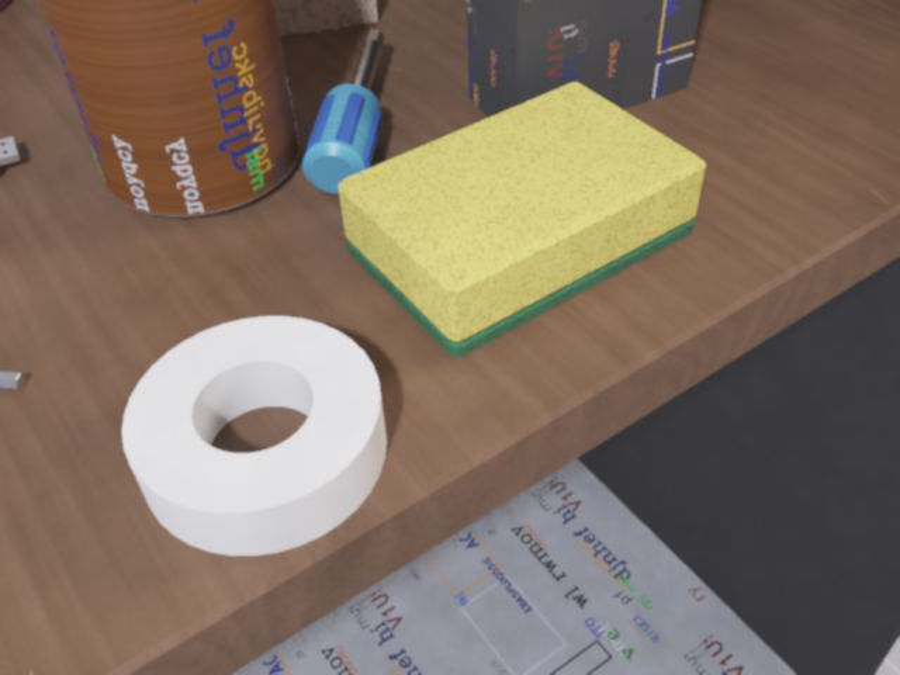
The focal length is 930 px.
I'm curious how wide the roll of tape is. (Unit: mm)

64

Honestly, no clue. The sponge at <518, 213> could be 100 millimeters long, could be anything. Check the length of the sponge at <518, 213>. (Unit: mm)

105

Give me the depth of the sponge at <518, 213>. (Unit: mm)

282

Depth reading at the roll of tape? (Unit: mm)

228

